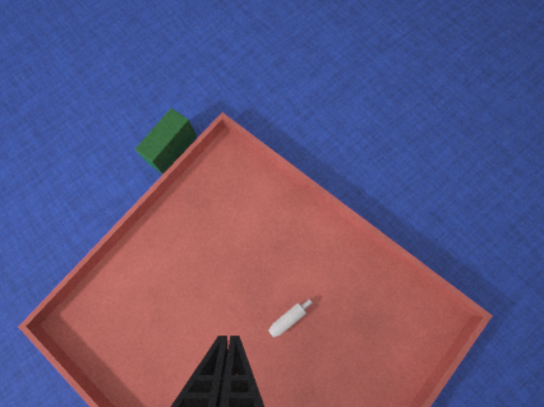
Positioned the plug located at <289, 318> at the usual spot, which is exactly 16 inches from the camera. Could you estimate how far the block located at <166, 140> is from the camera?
Around 17.4 inches.
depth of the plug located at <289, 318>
16 inches.
